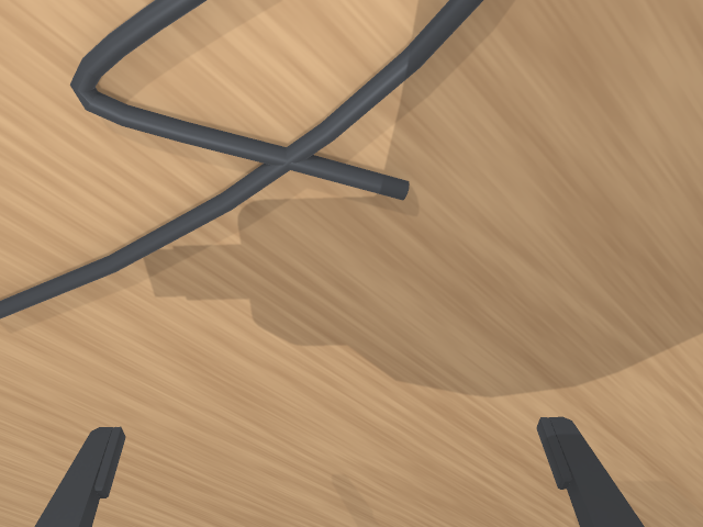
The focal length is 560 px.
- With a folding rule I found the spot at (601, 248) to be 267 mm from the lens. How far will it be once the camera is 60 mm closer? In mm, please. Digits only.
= 207
